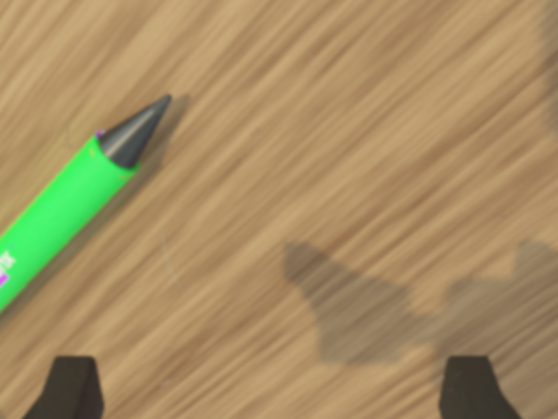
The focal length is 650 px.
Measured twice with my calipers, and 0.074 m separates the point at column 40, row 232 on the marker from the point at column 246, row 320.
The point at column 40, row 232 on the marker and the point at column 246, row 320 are 0.074 m apart.
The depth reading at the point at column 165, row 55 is 0.163 m.
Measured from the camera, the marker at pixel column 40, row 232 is 0.176 m away.
